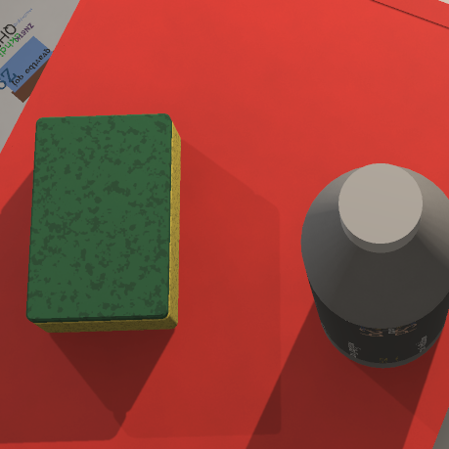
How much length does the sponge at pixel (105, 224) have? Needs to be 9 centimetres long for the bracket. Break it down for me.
Distance from the camera ~ 56.9 cm
Edges: (102, 331), (105, 115)
Size in the image = sqrt((105 - 102)**2 + (331 - 115)**2) = 216 px
Focal length ~ 1170 px
True size = distance from the camera * size in the image / focal length = 56.9 * 216 / 1170 = 10.5 cm
